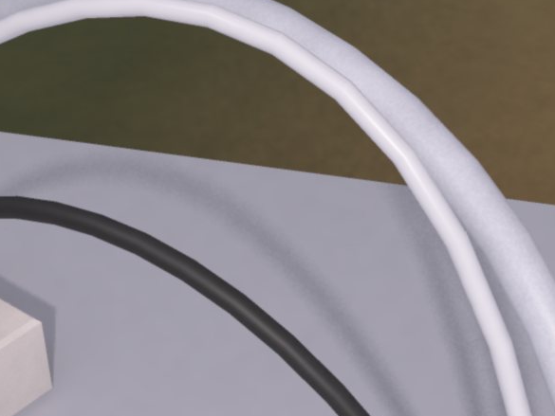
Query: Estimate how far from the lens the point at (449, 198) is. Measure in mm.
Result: 355 millimeters
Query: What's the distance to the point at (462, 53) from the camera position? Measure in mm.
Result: 2443 millimeters
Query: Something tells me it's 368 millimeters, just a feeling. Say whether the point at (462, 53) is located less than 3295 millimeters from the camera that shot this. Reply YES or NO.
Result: YES
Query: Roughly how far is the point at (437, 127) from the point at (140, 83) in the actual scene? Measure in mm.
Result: 2065 millimeters
